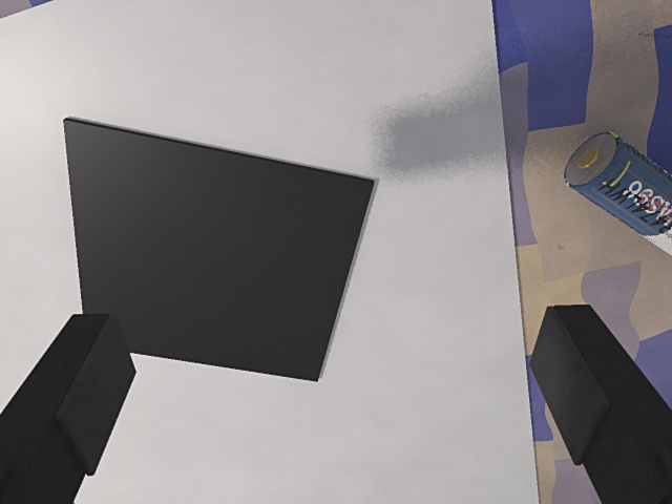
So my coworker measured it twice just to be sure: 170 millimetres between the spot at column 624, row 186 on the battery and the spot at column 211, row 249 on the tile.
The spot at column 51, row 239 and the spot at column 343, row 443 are 202 millimetres apart.
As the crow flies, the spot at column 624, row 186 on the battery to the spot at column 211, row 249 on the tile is 170 millimetres.
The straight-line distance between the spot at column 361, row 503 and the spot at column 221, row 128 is 279 millimetres.
